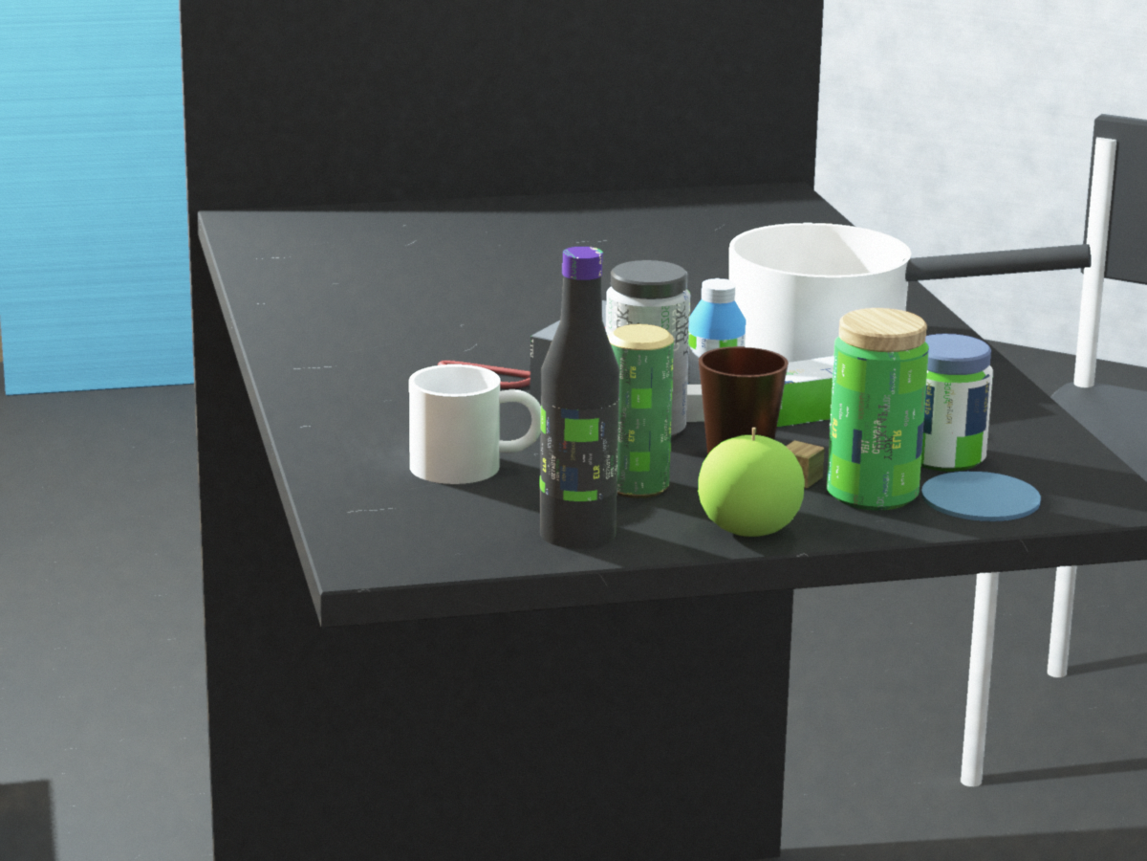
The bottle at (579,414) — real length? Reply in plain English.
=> I'd say 0.24 m.
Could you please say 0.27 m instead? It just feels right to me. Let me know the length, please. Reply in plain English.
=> I'd say 0.24 m.
